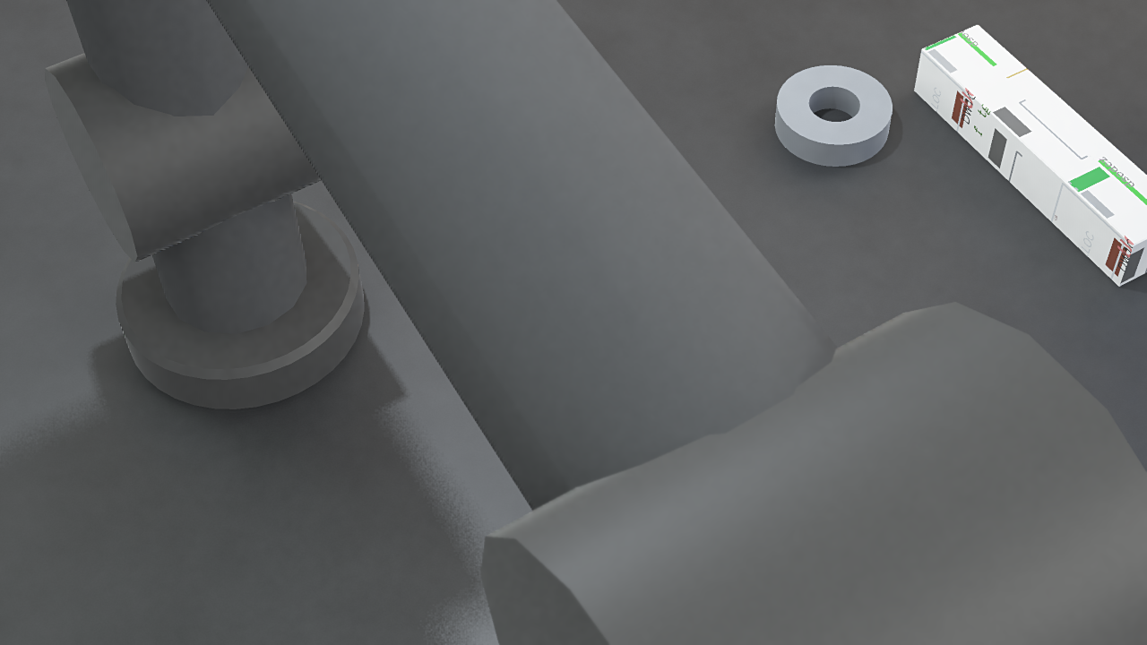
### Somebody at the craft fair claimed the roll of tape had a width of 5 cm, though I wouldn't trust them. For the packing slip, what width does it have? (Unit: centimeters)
About 7.1 cm across.

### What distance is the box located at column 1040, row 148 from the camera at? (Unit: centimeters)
Its depth is about 100.3 cm.

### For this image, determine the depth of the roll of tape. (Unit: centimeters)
Estimated at 103.8 cm.

